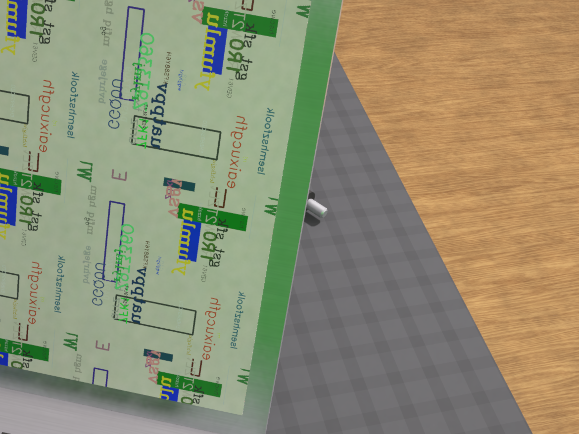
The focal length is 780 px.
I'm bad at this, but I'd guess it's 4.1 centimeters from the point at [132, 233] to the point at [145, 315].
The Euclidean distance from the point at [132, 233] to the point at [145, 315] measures 3 centimeters.
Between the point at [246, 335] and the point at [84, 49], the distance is 10.8 centimeters.
